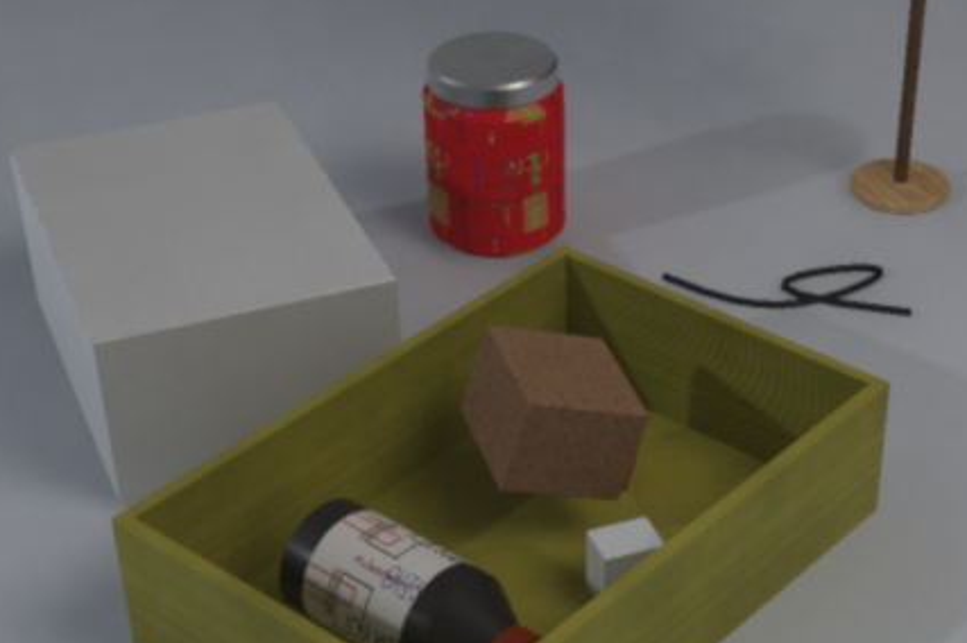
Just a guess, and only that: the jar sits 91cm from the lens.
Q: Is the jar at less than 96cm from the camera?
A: No.
